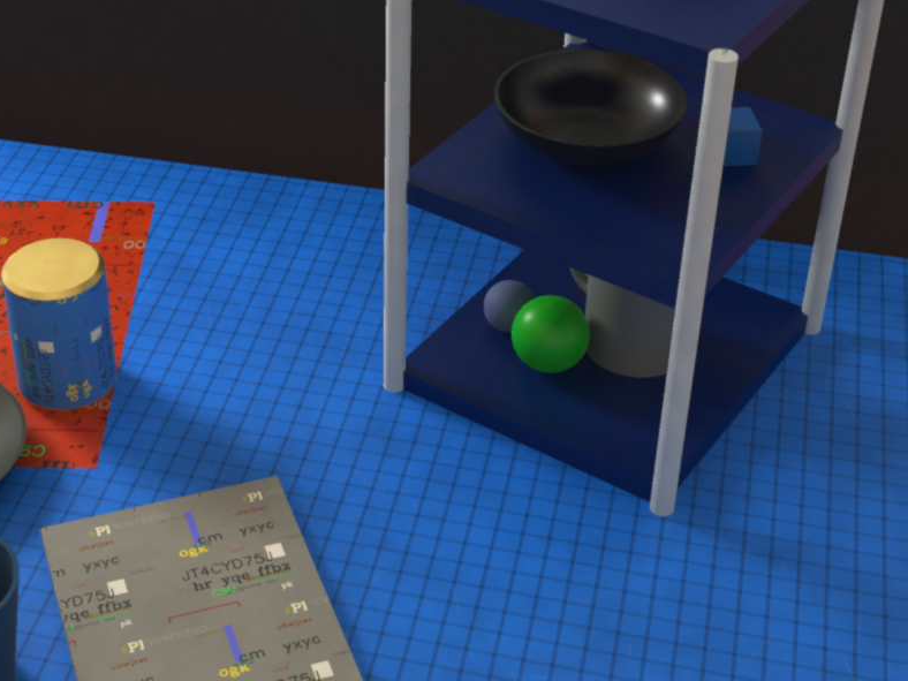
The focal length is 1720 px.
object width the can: 0.07m.
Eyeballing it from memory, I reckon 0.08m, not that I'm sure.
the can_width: 0.07m.
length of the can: 0.13m.
